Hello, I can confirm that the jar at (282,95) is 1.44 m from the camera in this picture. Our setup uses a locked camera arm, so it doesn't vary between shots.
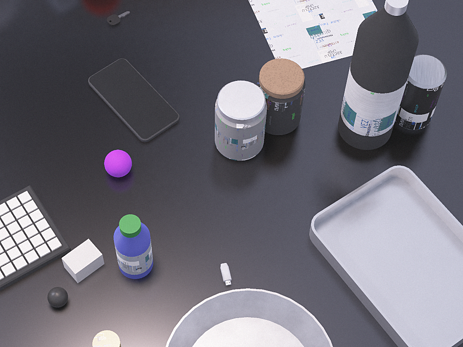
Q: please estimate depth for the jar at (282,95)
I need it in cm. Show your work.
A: Distance from the camera ~ 144.0 cm (given)
So the depth is 144.0 cm.
